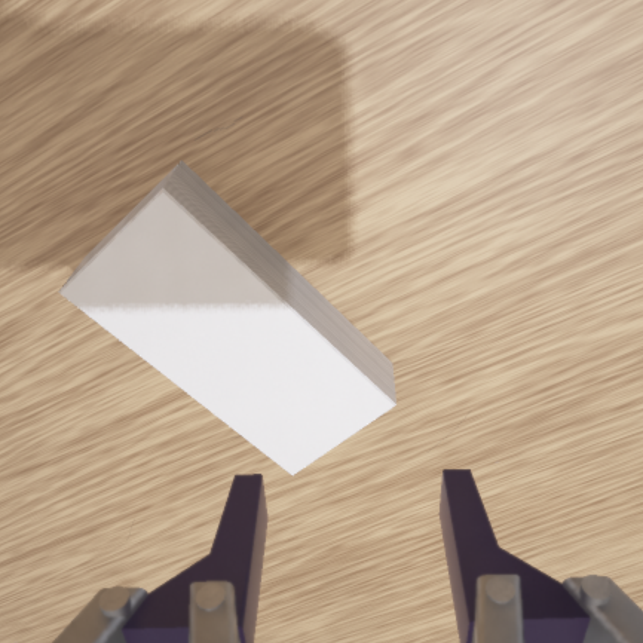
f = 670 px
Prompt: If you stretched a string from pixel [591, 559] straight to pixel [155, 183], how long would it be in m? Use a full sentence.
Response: Pixel [591, 559] and pixel [155, 183] are 0.285 m apart.

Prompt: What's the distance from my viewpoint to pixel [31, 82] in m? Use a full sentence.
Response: Along the camera's viewing axis, pixel [31, 82] is 0.231 m out.

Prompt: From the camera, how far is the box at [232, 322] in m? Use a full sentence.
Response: Relative to the camera, the box at [232, 322] sits at a depth of 0.241 m.

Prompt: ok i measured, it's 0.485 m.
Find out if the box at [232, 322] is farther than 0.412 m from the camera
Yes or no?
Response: yes

